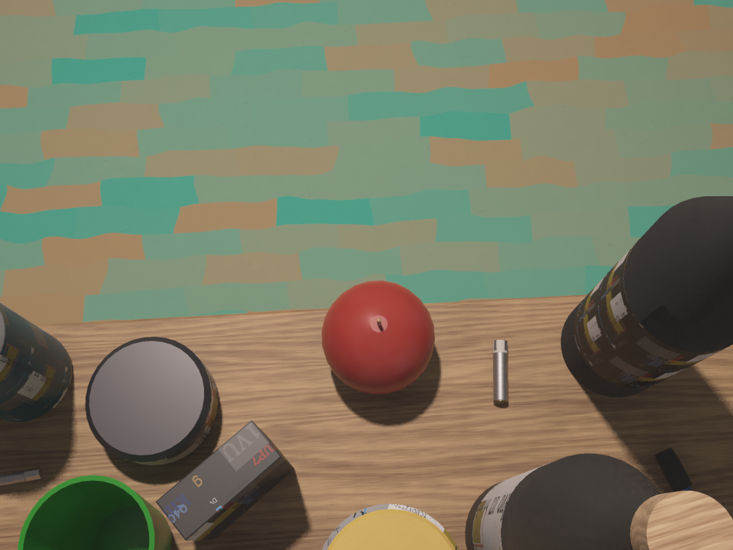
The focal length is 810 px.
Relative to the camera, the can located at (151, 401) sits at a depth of 54.1 cm.
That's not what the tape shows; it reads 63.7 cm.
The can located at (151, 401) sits 63.7 cm from the camera.
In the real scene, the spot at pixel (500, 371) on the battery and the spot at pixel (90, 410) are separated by 33.3 cm, point to point.
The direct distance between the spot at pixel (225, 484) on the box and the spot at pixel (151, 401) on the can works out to 12 cm.
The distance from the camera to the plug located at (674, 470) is 65.1 cm.
